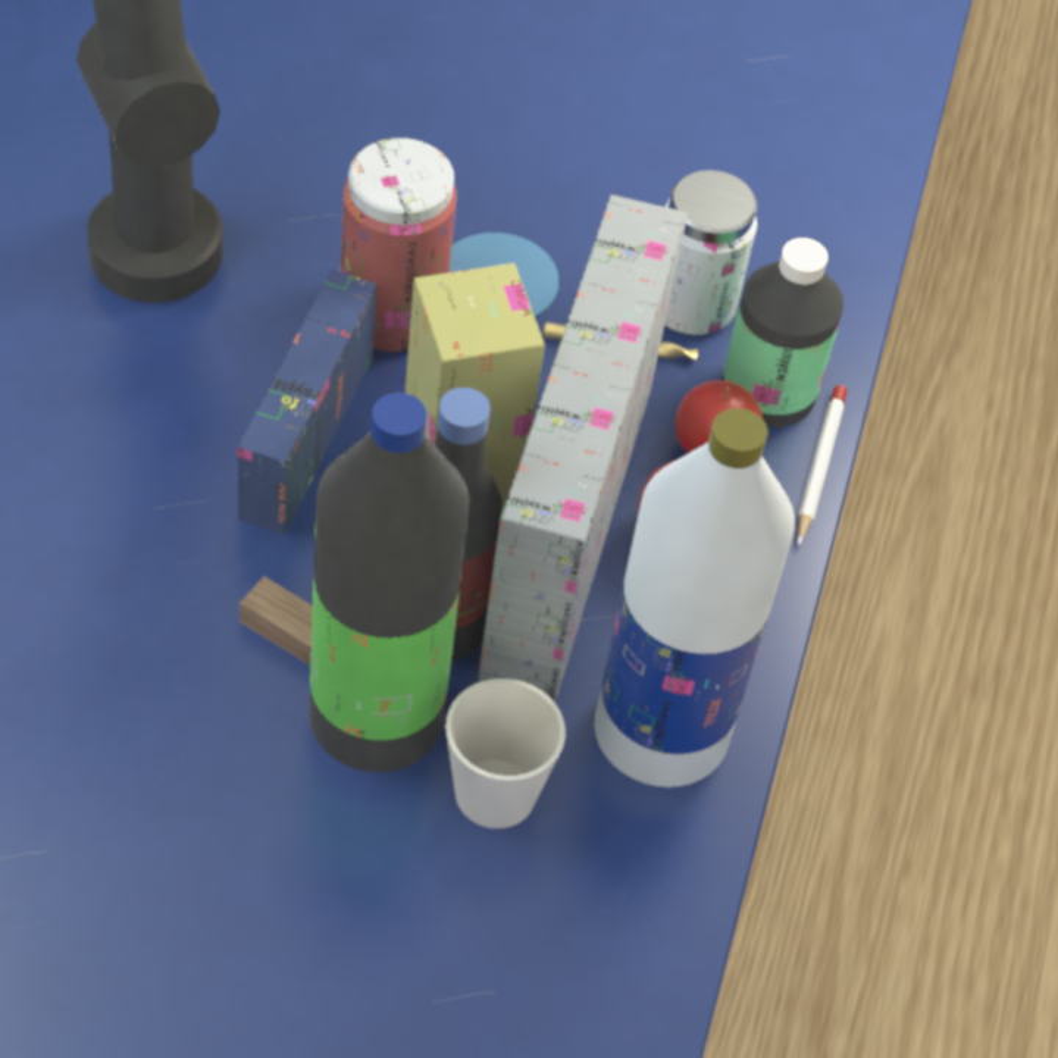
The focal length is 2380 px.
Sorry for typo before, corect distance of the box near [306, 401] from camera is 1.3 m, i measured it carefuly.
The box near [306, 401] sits 1.3 m from the camera.
